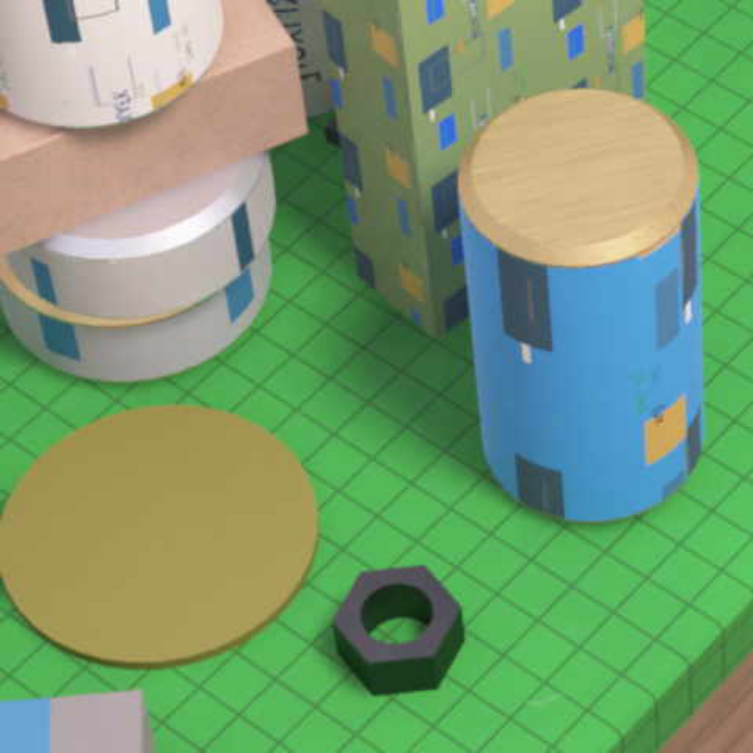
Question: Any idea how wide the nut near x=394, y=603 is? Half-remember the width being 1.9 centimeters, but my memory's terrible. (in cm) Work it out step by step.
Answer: Depth ≈ 99.6 cm
Edge pixels: (335, 637), (461, 623)
Span in the image = √((461 − 335)² + (637 − 623)²) = 127 px
Focal length ≈ 3510 px
True span = depth × span in the image / focal length = 99.6 × 127 / 3510 = 3.6 cm
